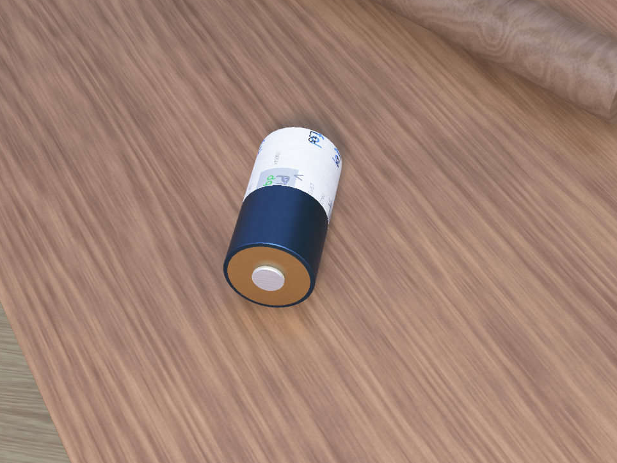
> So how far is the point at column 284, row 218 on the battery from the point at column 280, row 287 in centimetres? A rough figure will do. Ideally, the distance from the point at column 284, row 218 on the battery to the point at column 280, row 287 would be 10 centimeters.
That's roughly 2 centimeters.
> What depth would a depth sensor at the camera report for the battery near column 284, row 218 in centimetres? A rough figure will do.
Around 32 centimeters.
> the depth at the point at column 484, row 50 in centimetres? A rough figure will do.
The camera is 41 centimeters from the point at column 484, row 50.
